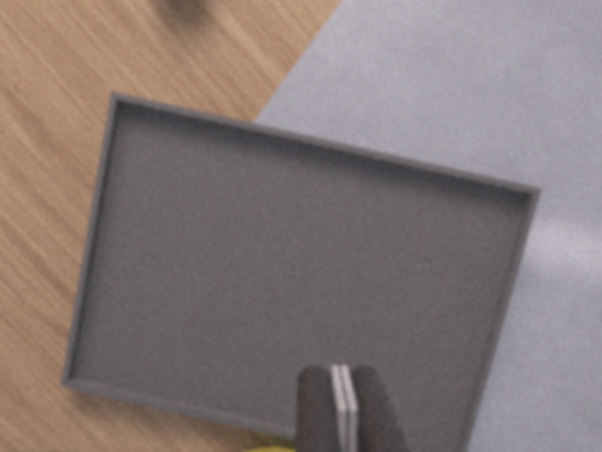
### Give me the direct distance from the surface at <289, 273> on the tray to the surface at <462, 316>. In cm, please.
12.1 centimeters

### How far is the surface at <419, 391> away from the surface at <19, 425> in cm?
28.7 centimeters

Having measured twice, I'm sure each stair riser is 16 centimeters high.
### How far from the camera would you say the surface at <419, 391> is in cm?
38.9 centimeters

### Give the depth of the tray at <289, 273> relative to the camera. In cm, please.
38.6 centimeters

